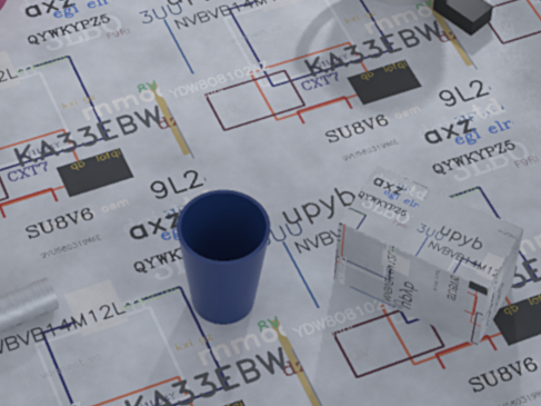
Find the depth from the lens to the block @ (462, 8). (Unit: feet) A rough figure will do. 5
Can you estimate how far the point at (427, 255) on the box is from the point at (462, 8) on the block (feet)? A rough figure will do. 1
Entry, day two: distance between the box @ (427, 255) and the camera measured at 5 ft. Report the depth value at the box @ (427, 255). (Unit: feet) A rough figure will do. 5
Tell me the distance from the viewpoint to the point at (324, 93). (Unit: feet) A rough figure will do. 6
